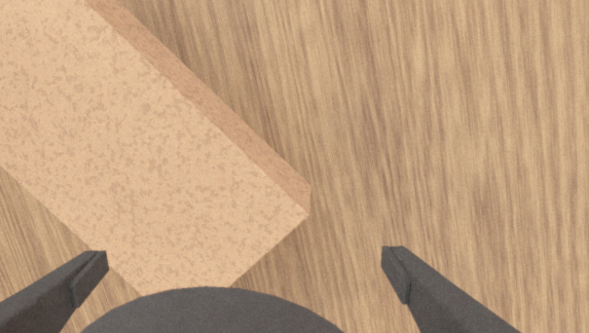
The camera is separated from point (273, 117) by 18.8 cm.
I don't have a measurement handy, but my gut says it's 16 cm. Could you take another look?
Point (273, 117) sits 18.8 cm from the camera.
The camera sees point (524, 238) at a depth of 19.9 cm.
